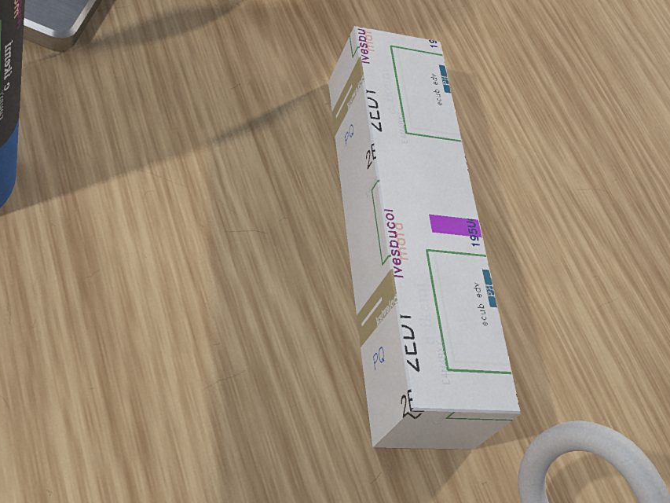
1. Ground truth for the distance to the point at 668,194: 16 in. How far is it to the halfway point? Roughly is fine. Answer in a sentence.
That comes to 8 in.
